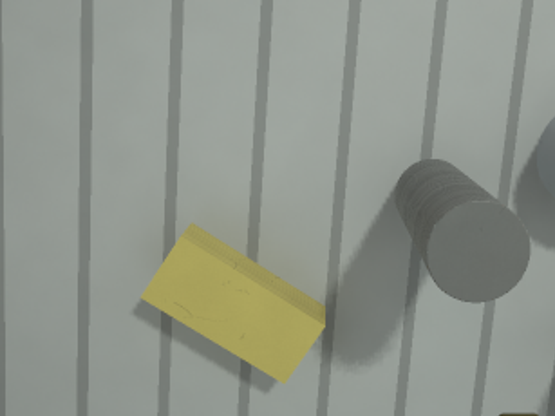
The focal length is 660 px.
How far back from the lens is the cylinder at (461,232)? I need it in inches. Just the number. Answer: 6.6
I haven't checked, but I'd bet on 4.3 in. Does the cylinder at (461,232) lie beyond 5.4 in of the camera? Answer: yes
